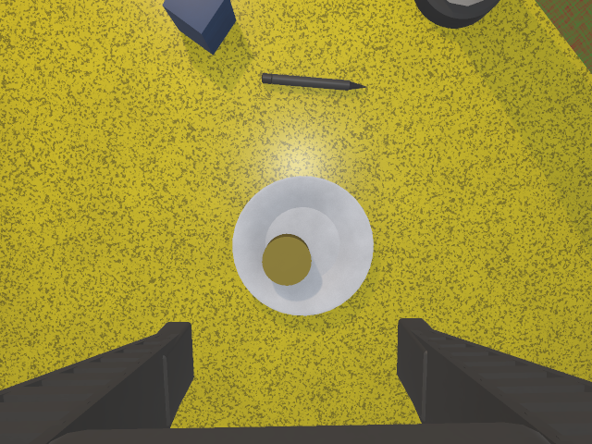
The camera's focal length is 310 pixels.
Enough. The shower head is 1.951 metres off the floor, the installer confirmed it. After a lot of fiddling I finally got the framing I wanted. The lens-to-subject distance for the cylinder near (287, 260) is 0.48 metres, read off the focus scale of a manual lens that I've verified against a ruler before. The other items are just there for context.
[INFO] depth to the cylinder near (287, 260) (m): 0.48
